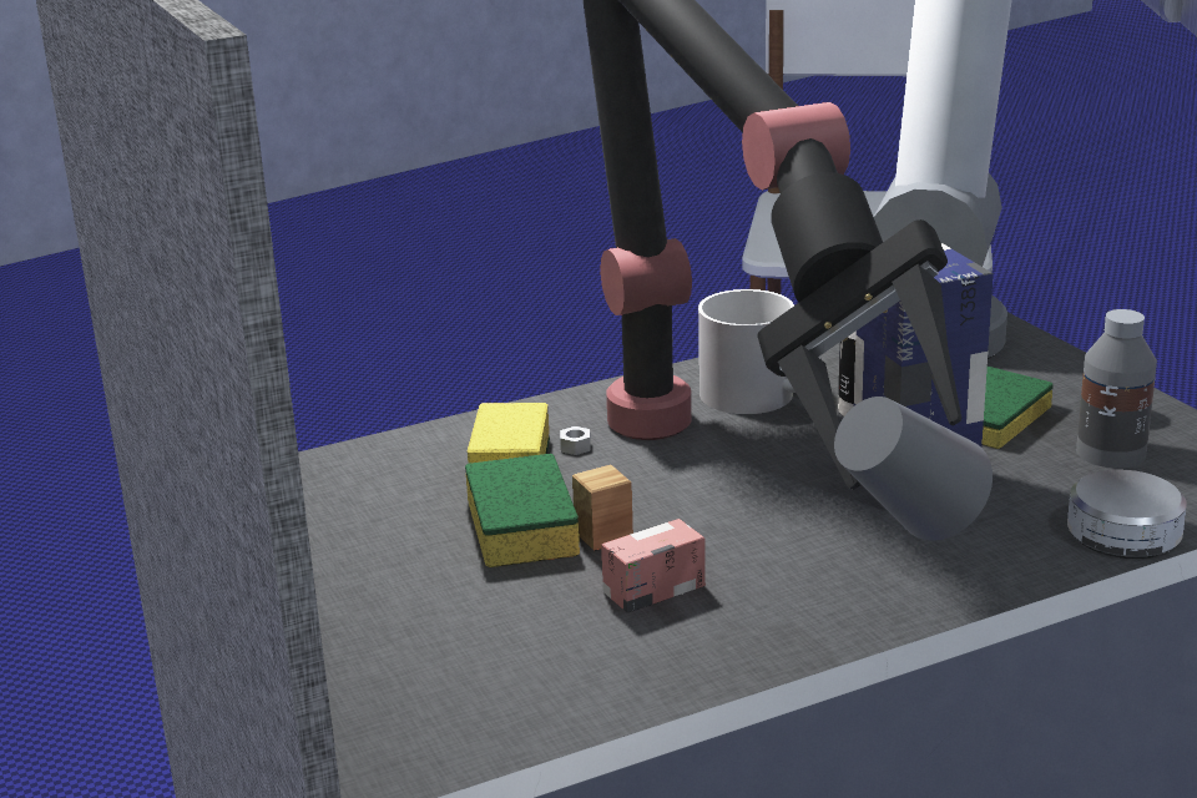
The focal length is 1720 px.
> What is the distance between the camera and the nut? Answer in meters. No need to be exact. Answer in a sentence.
I'd estimate 1.5 m.
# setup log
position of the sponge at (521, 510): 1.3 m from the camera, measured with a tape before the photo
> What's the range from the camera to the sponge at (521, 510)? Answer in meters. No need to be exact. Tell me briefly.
From what you told me, 1.3 m.
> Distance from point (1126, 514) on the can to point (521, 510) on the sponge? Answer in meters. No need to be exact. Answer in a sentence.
I get 0.4 m.
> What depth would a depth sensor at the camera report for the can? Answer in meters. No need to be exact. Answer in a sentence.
That's 1.3 m.
